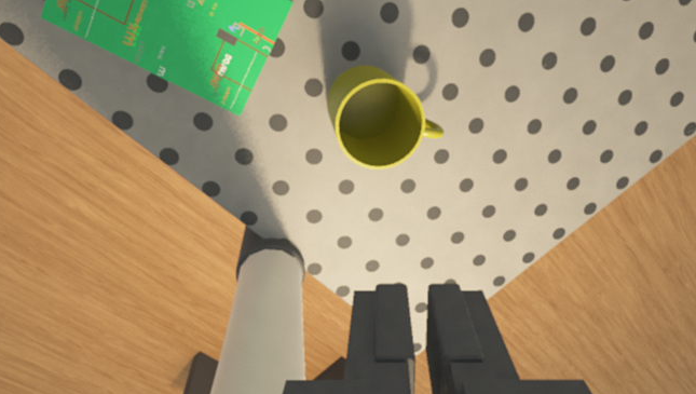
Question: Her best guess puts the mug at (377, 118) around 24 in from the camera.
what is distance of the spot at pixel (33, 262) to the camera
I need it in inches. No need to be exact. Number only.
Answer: 51

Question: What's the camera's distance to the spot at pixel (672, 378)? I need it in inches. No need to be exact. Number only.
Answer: 77

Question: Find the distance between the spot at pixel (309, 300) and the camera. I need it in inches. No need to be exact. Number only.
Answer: 58

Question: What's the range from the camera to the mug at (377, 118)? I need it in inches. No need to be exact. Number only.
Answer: 19

